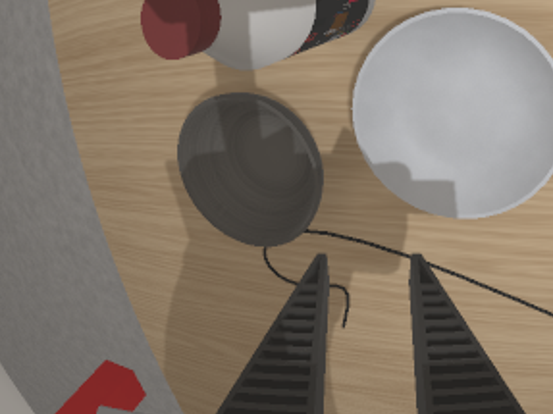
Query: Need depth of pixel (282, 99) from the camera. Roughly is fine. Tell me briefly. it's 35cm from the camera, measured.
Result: Based on your figure, 35cm.
